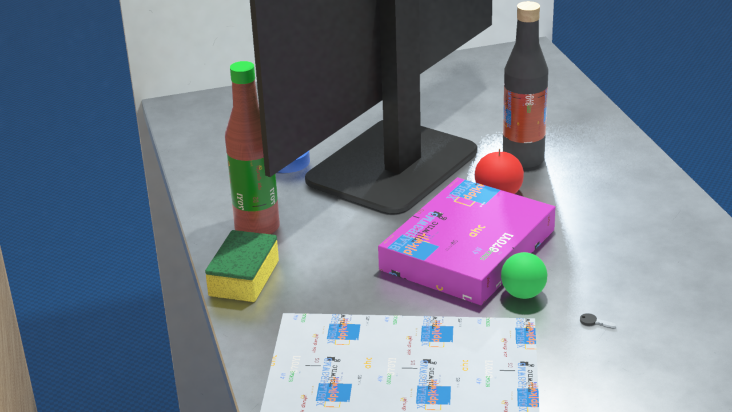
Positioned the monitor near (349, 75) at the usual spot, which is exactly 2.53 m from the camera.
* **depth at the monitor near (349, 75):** 2.53 m
